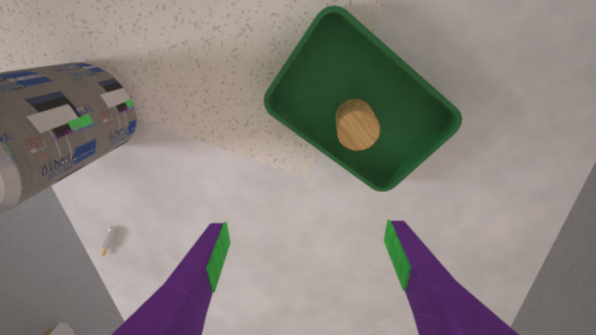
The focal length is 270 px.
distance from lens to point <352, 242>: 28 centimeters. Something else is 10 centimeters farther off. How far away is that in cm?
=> 38 centimeters.
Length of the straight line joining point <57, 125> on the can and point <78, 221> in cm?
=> Around 19.3 centimeters.
